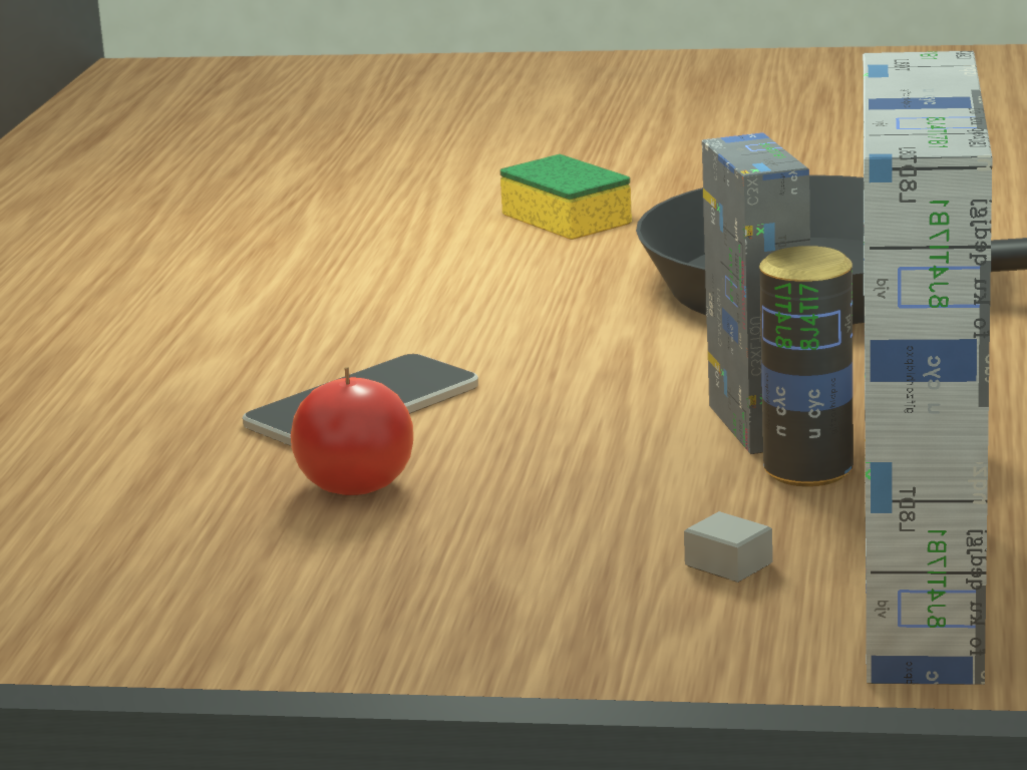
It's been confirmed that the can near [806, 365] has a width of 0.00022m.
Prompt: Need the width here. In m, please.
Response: Roughly 0.05m. The 0.00022m figure must have the wrong number or unit.

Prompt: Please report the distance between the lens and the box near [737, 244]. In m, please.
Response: 1.51m

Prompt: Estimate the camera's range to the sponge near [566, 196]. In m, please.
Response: 1.95m

